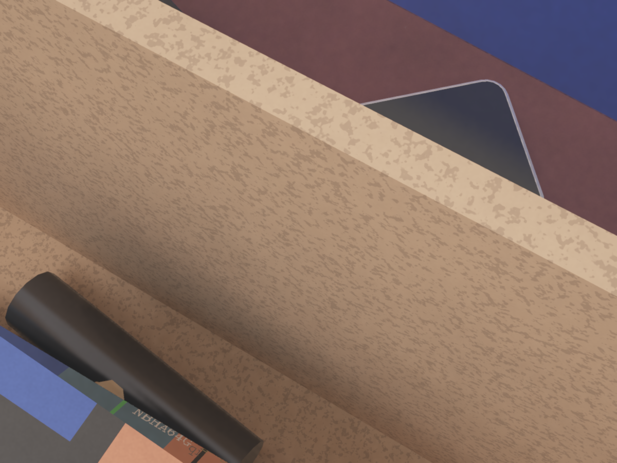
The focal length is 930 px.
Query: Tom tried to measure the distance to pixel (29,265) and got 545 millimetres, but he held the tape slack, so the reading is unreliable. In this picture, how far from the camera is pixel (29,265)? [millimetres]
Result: 394 millimetres.
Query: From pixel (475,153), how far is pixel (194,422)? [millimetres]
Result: 168 millimetres.
